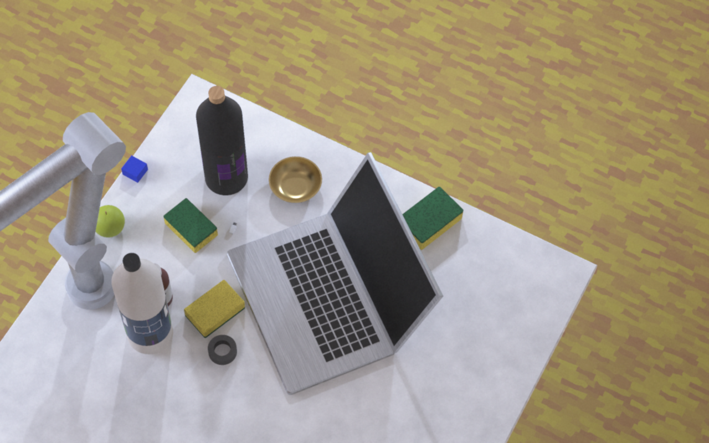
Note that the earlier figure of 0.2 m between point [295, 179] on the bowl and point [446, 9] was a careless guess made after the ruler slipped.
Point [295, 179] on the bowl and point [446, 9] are 1.29 m apart.
